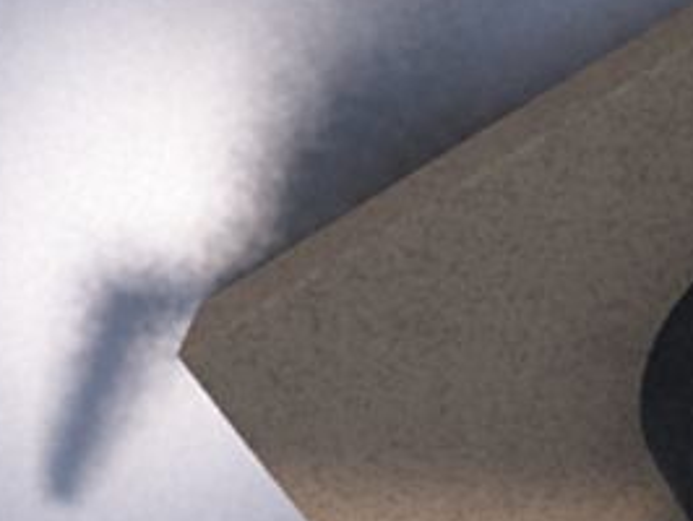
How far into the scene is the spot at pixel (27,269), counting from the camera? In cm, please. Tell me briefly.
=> It's 12.5 centimeters away.
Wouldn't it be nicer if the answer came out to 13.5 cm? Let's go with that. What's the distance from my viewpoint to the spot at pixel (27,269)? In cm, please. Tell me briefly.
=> Maybe 12.5 centimeters.
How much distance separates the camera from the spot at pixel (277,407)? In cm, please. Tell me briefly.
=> 11 centimeters, roughly.
